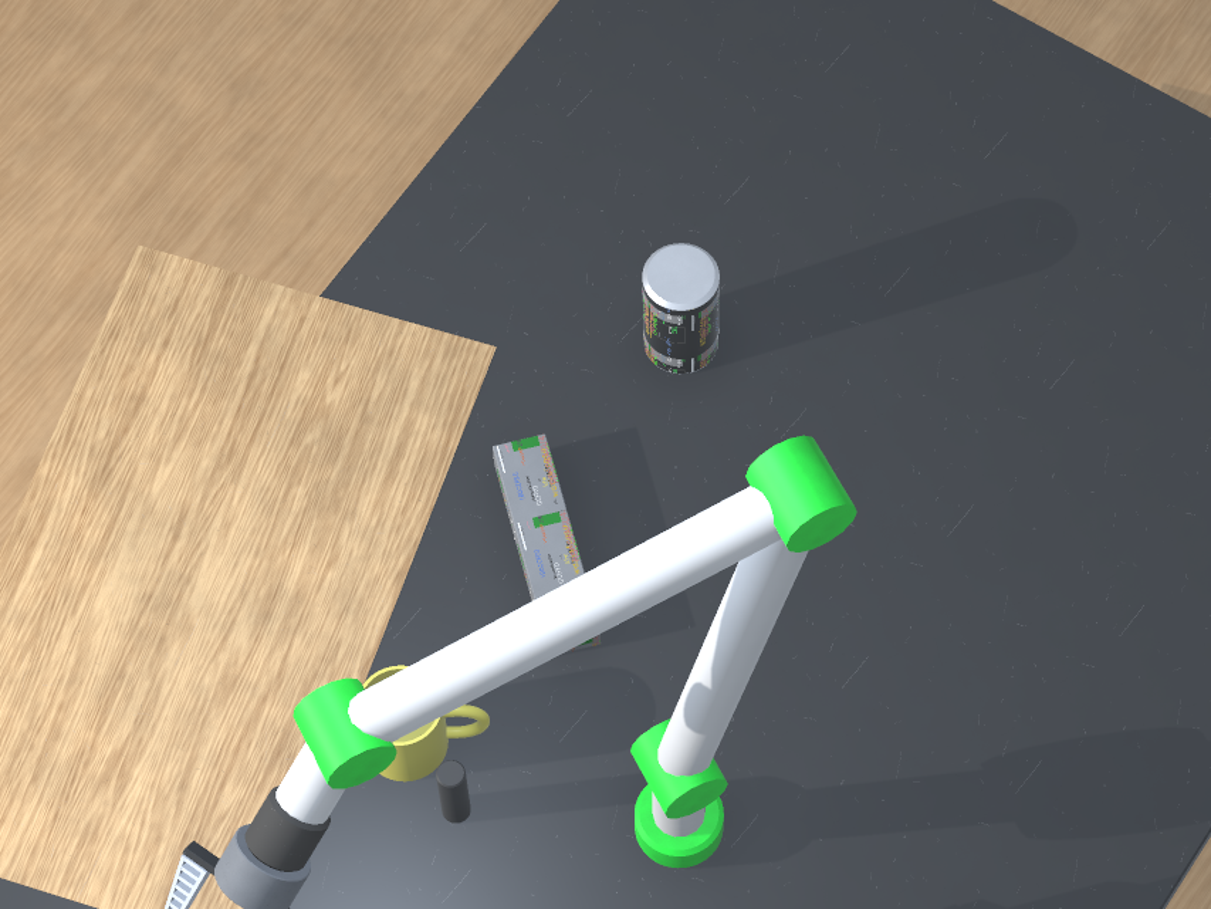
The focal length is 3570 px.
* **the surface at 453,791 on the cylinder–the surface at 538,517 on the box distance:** 0.27 m
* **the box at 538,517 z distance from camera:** 3.03 m
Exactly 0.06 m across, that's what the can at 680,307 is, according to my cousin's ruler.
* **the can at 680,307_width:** 0.06 m
